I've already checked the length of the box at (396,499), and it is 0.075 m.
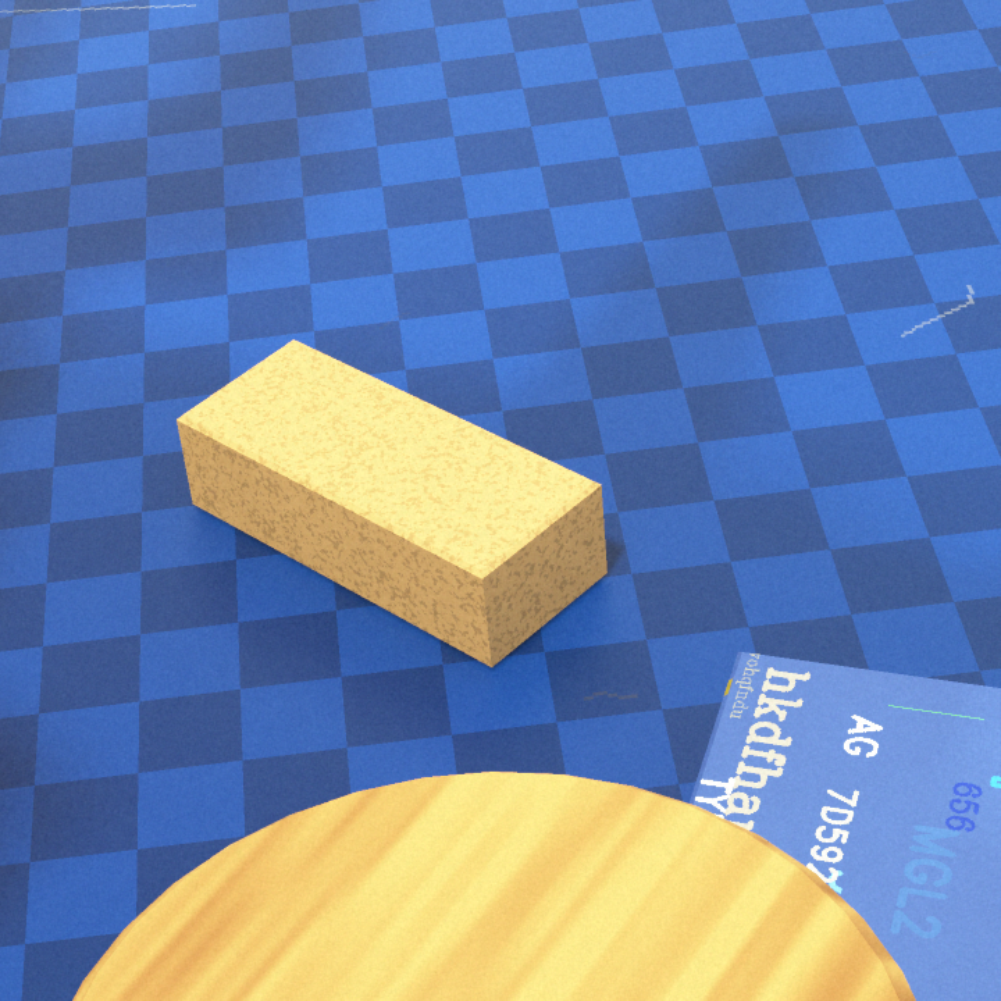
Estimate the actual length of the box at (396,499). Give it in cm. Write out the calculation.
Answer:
Physical size: about 7.5 cm (your figure)
No estimate is needed, so the answer is 7.5 cm.
